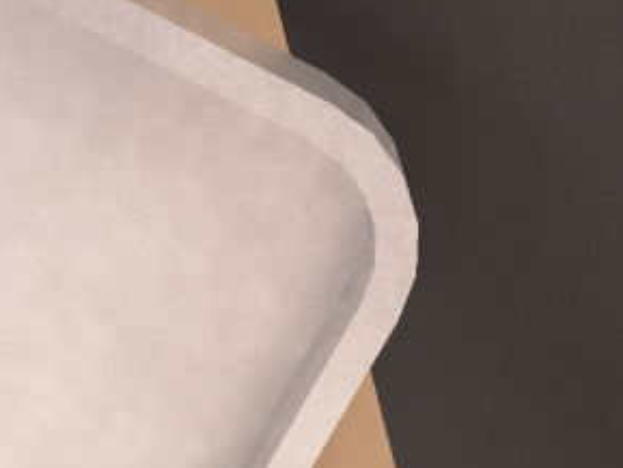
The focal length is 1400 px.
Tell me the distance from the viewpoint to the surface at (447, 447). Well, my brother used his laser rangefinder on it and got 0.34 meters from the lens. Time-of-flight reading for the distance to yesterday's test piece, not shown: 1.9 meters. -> 0.34 meters
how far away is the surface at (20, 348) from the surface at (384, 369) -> ~0.086 meters
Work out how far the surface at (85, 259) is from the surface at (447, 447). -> ~0.099 meters
